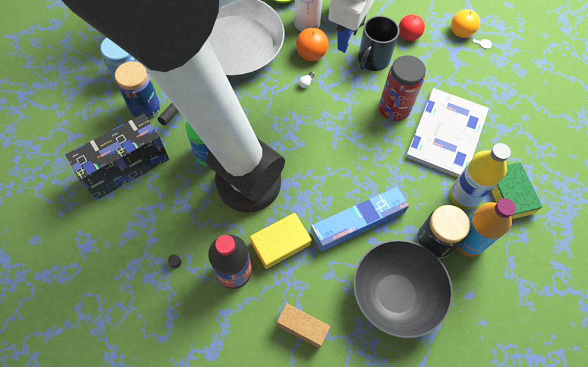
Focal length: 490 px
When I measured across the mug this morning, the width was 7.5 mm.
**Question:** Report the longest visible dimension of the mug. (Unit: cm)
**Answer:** 12 cm

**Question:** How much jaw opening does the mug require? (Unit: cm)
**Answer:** Roughly 7.5 cm. The 7.5 mm figure must have the wrong number or unit.

